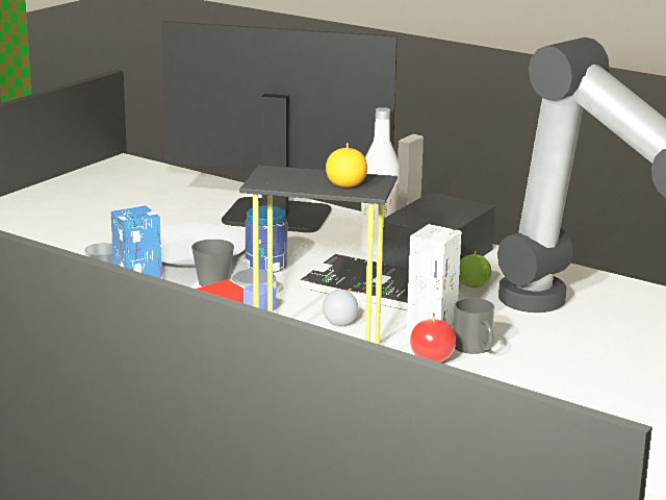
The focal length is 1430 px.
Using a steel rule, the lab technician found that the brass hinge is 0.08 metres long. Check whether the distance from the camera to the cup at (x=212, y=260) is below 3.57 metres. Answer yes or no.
Yes.

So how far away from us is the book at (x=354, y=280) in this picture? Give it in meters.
Along the camera's viewing axis, the book at (x=354, y=280) is 2.79 metres out.

